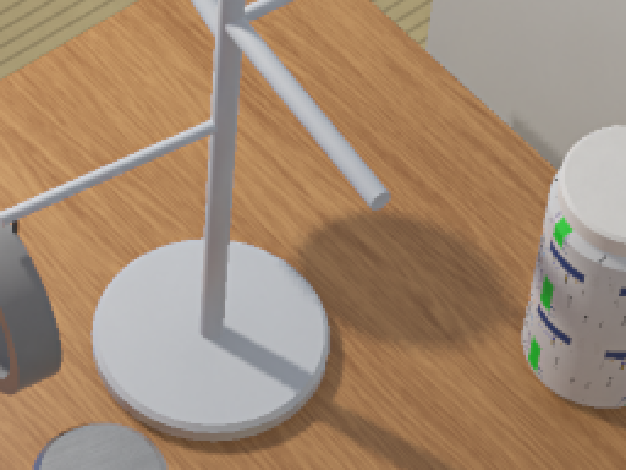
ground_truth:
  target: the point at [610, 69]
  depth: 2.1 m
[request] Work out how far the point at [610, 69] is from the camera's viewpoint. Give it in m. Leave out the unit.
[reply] 2.1
